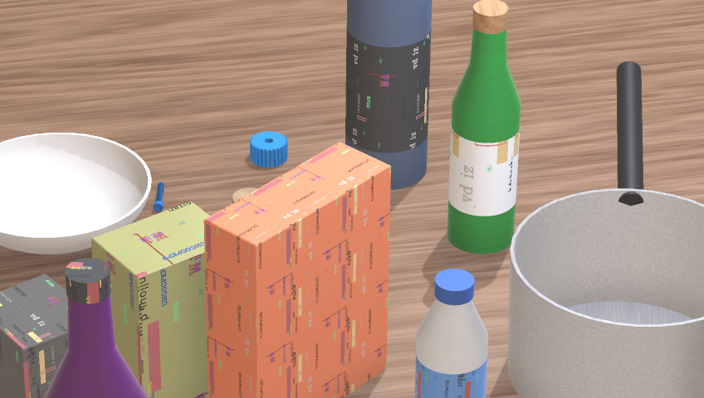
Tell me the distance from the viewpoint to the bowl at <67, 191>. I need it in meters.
2.33 metres
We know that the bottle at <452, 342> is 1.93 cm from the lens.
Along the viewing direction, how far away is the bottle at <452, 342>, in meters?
1.93 cm can't be right. It looks like about 1.93 metres.
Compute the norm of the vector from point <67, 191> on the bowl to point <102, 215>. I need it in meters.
0.05 metres
